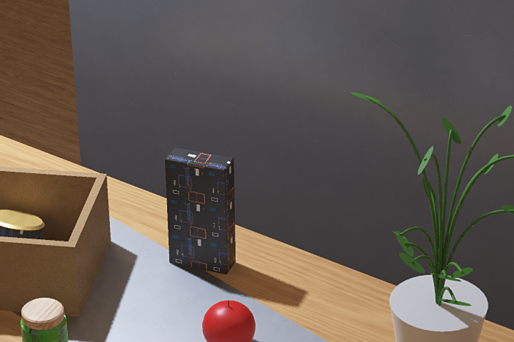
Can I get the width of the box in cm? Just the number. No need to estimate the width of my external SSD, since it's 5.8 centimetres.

10

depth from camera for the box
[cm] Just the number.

244

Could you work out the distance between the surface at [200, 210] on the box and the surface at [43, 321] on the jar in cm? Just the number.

34

